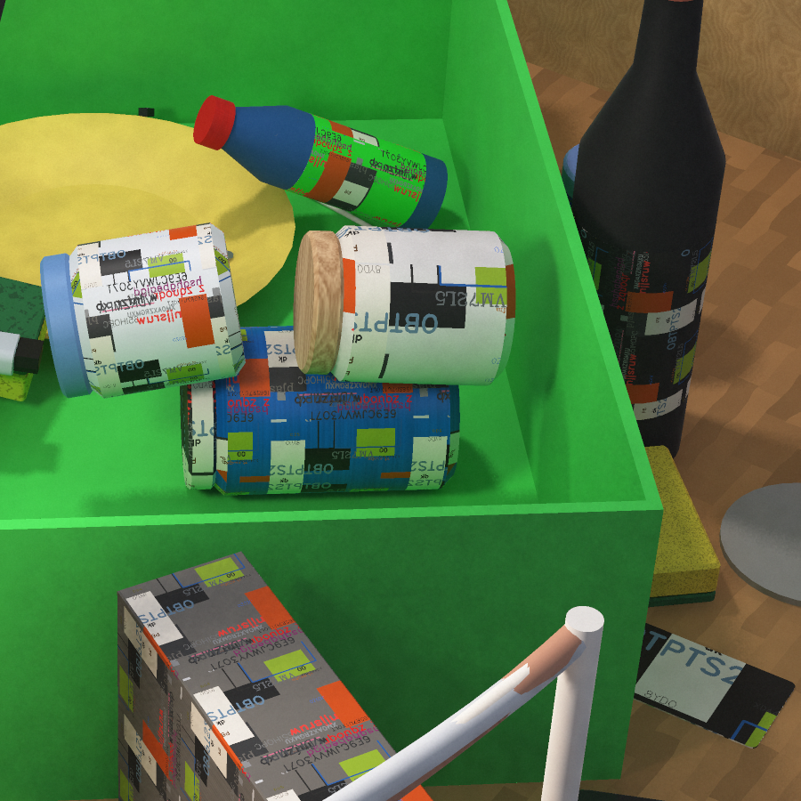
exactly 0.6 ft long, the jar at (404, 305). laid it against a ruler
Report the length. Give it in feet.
0.6 ft
